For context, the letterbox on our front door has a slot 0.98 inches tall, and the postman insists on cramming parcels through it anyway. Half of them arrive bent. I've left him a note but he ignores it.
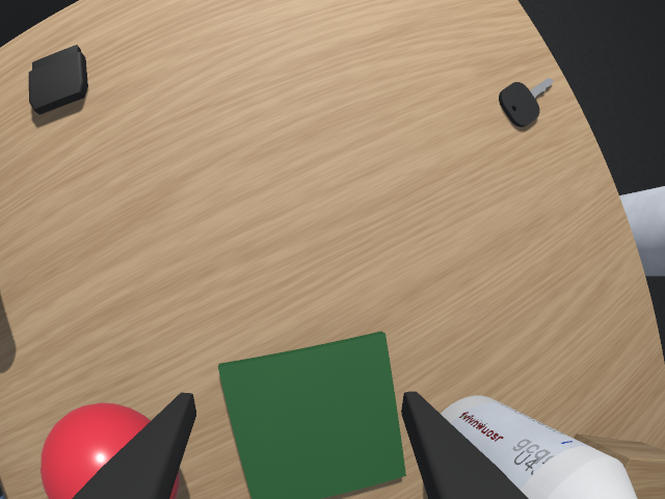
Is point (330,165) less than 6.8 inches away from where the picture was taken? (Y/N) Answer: N
